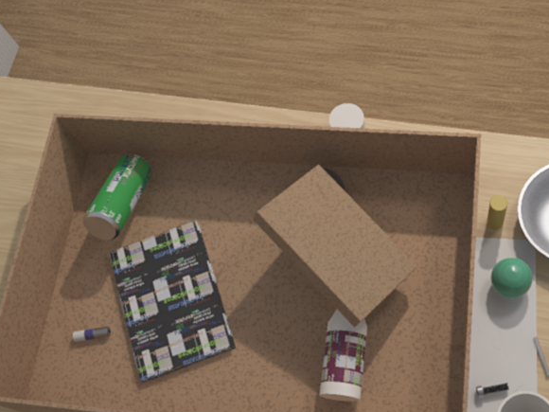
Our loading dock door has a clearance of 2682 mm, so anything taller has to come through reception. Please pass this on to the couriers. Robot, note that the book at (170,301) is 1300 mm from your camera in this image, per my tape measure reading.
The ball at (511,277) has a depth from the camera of 1165 mm.
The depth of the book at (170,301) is 1300 mm.
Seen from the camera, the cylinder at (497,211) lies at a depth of 1191 mm.
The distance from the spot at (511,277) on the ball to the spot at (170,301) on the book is 538 mm.
